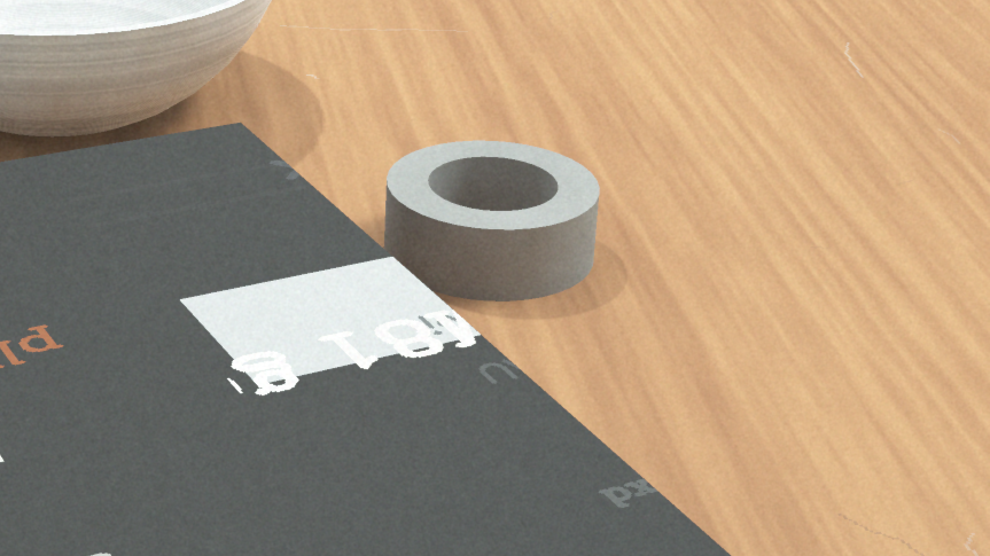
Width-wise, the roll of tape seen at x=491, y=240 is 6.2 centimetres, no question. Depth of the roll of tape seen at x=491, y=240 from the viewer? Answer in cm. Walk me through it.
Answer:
Physical size = 6.2 cm (your figure)
Endpoints: (385, 214), (596, 228)
Apparent size = √((596 − 385)² + (228 − 214)²) = 211 px
Focal length ≈ 2190 px
Depth = focal length × physical size / apparent size = 2190 × 6.2 / 211 = 64.4 cm
